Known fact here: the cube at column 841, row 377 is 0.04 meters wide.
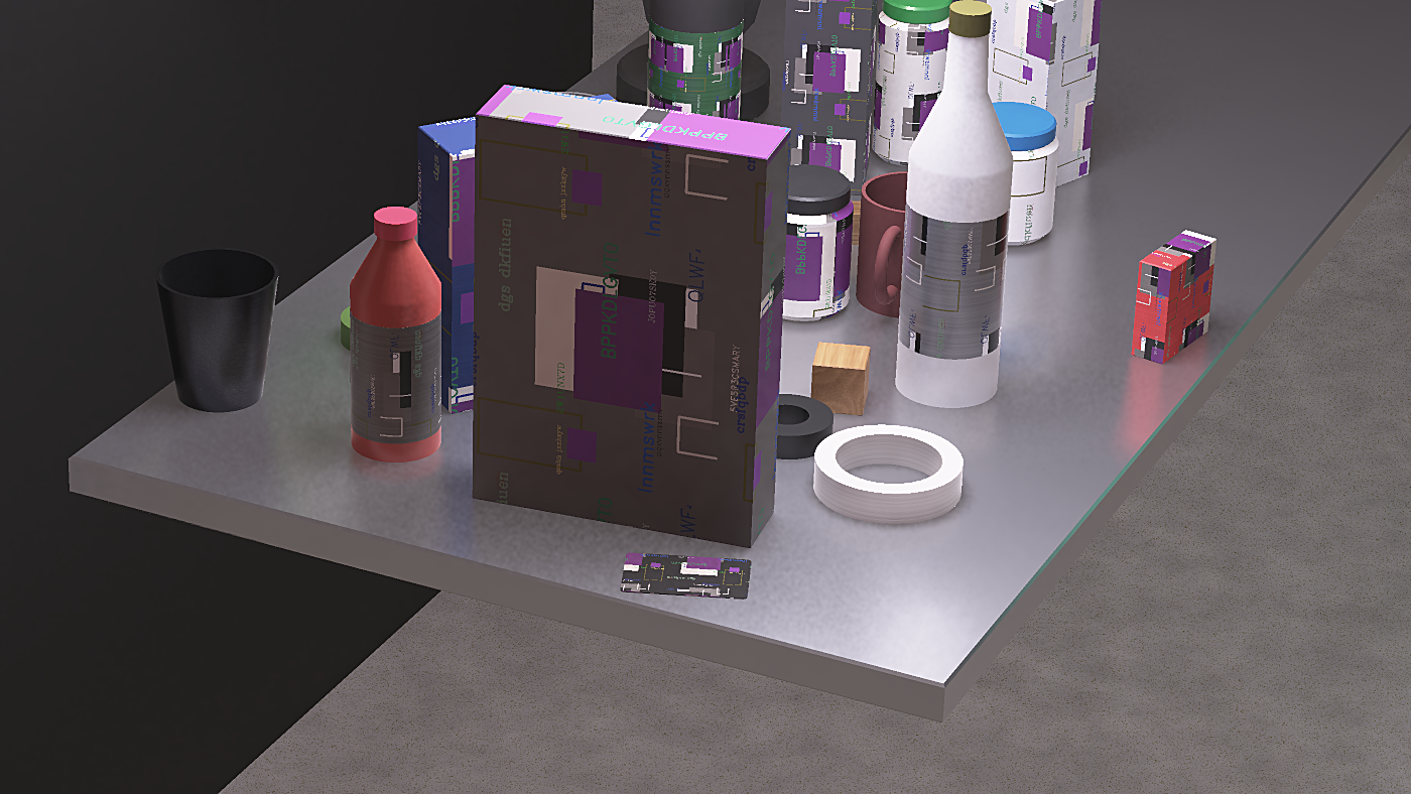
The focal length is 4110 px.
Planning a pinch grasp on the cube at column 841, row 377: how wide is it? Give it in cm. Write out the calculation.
Real span: about 4.0 cm (your figure)
So the width is 4.0 cm.
